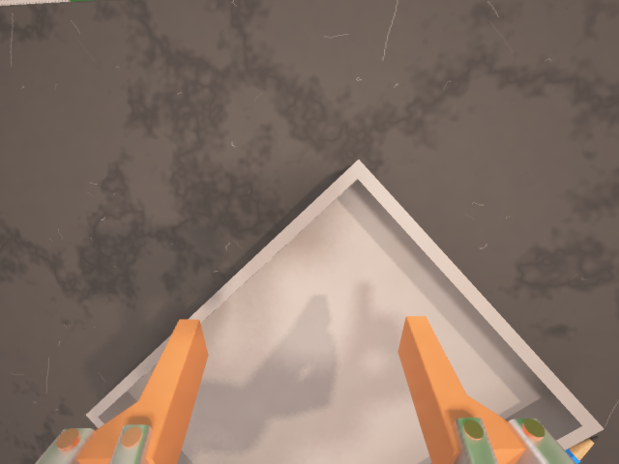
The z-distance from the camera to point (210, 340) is 21 cm.
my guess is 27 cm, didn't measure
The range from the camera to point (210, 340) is 21 cm.
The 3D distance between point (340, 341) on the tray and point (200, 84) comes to 17 cm.
